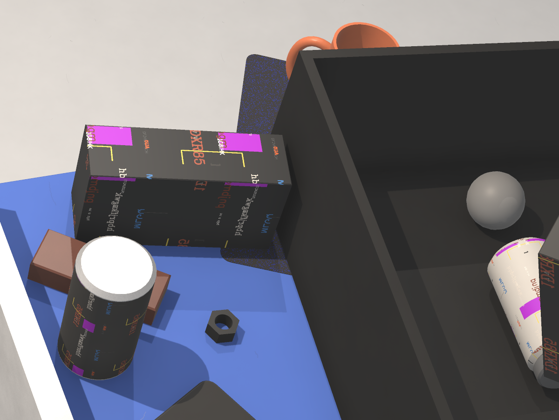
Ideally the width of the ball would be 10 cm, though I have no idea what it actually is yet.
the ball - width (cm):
6
